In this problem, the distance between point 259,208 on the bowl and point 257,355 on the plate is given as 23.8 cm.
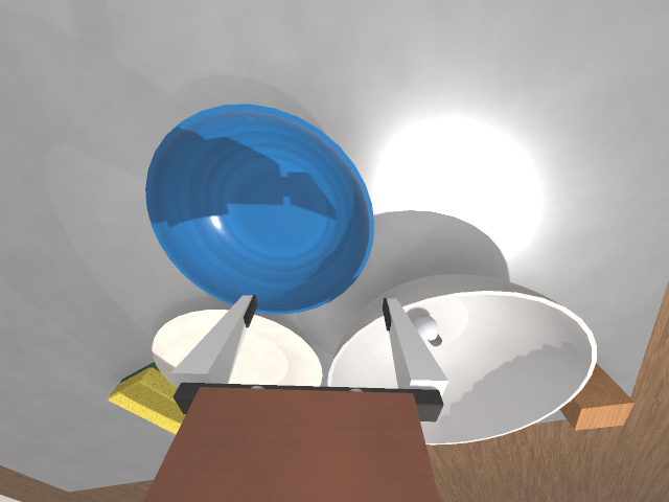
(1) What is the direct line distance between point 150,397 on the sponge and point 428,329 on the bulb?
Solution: 43.7 cm.
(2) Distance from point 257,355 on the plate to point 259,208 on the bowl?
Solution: 23.8 cm.
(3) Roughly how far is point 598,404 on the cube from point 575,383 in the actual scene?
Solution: 14 cm.
